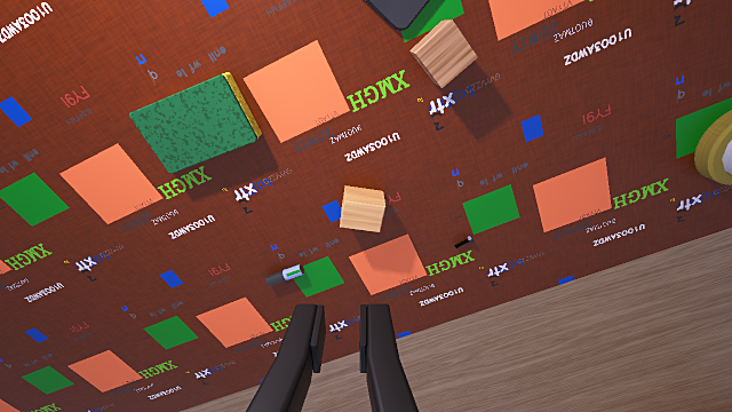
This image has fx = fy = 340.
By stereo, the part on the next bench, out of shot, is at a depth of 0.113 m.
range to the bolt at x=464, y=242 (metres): 0.43
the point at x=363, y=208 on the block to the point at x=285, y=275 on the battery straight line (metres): 0.152
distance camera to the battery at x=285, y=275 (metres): 0.438
